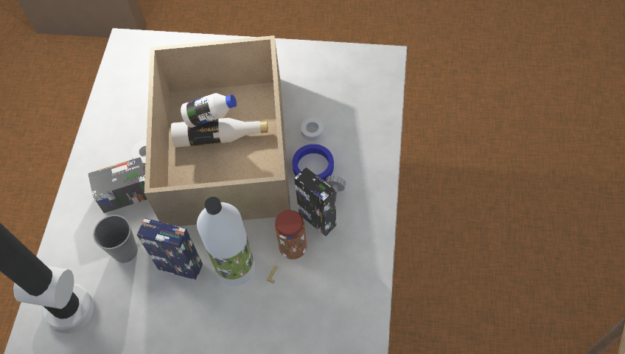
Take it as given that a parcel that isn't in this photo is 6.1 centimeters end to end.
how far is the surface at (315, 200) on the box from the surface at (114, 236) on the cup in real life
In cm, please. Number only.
47
